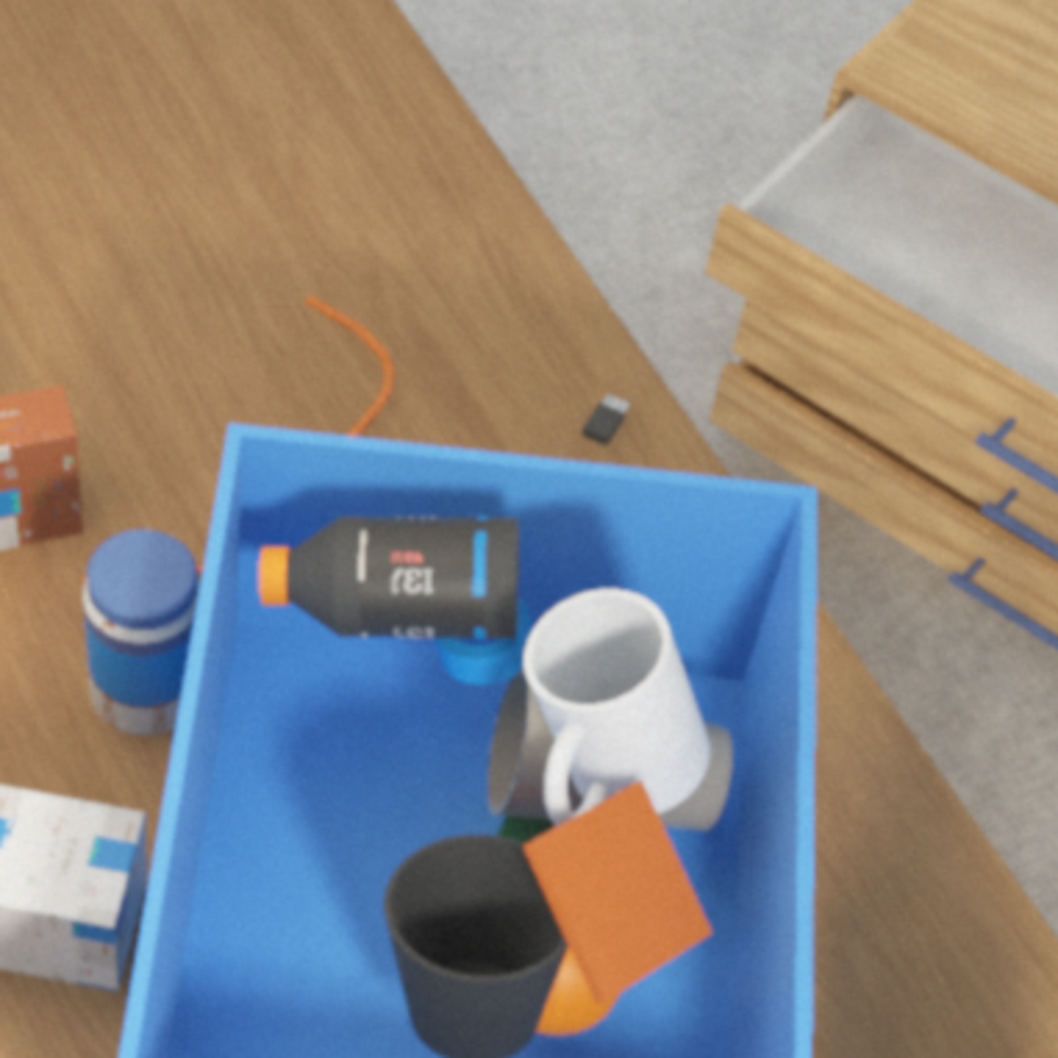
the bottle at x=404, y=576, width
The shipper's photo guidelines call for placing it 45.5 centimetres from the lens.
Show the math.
Distance ≈ 127.2 cm
Endpoints: (390, 517), (390, 637)
Span in pixels = 637 − 517 = 120 px
Focal length ≈ 2550 px
True span = distance × span in pixels / focal length = 127.2 × 120 / 2550 = 6.0 cm
